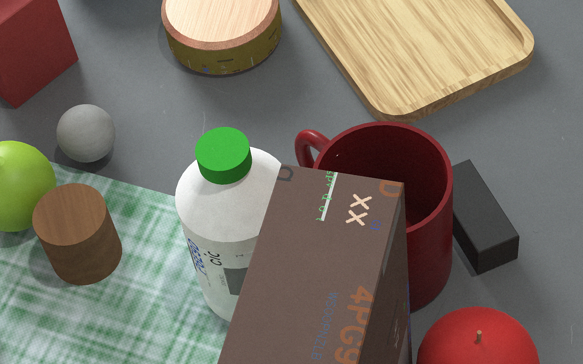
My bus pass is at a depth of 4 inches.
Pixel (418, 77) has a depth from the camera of 34.9 inches.
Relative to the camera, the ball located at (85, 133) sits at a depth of 33.2 inches.
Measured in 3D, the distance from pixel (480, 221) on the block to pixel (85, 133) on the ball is 10.5 inches.
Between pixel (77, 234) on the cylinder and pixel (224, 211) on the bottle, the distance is 4.9 inches.
